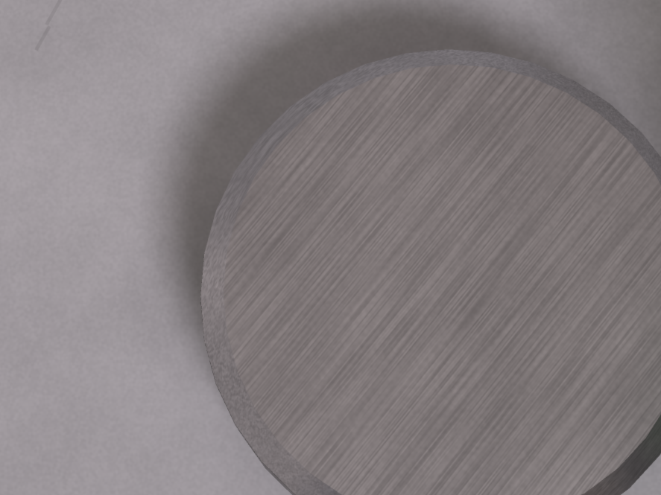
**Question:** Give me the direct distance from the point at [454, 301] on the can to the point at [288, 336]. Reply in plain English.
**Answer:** As the crow flies, the point at [454, 301] on the can to the point at [288, 336] is 2.8 cm.

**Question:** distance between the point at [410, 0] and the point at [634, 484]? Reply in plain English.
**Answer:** The straight-line distance between the point at [410, 0] and the point at [634, 484] is 10.2 cm.

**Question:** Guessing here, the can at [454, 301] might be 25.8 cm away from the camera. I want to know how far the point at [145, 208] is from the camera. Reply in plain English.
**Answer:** Seen from the camera, the point at [145, 208] lies at a depth of 28 cm.

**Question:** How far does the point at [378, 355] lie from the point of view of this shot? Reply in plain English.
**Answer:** Seen from the camera, the point at [378, 355] lies at a depth of 24 cm.

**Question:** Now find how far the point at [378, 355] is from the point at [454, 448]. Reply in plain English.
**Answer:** A string stretched from the point at [454, 448] to the point at [378, 355] would measure 1.9 cm.

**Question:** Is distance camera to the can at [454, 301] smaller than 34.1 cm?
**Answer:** Yes

